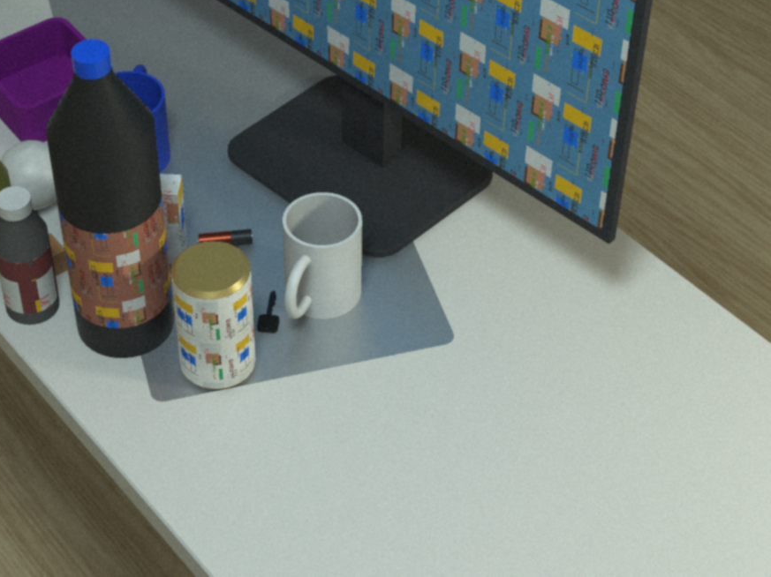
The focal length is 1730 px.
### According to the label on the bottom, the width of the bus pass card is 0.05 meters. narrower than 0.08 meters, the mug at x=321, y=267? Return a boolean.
True

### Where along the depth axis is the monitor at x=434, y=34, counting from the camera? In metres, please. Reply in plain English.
About 1.47 meters from the camera.

